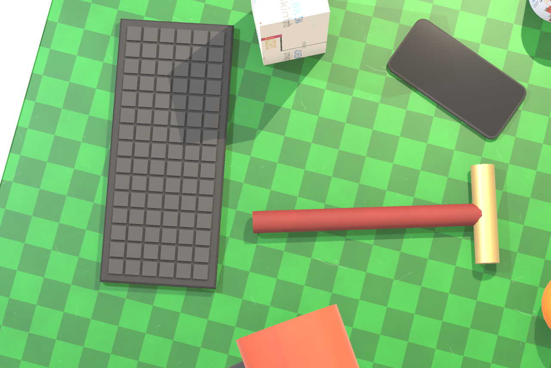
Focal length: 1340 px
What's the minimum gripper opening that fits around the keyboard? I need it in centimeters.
13 centimeters

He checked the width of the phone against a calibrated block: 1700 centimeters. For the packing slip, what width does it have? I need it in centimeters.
It looks closer to 7 centimeters, so I'd double-check that 1700 centimeters.

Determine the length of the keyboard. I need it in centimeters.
30 centimeters

